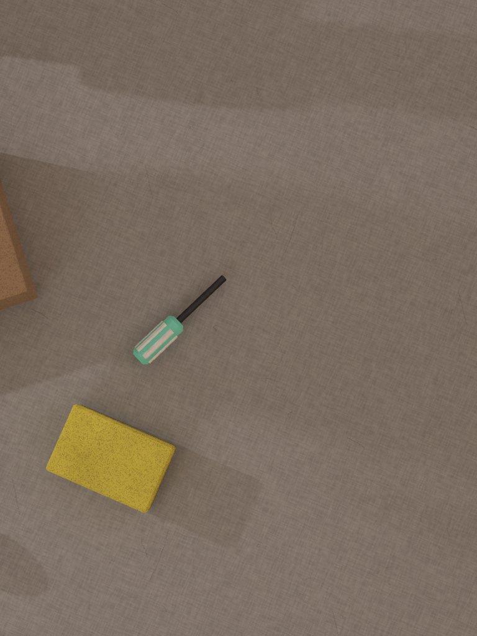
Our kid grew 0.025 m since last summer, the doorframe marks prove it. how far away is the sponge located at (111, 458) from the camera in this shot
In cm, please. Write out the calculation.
Real span ~ 9.4 cm
Opposite edges: (60, 435), (162, 480)
Apparent span = sqrt((162 - 60)**2 + (480 - 435)**2) = 111 px
Focal length ~ 1120 px
Depth = focal length * real span / apparent span = 1120 * 9.4 / 111 = 94.8 cm
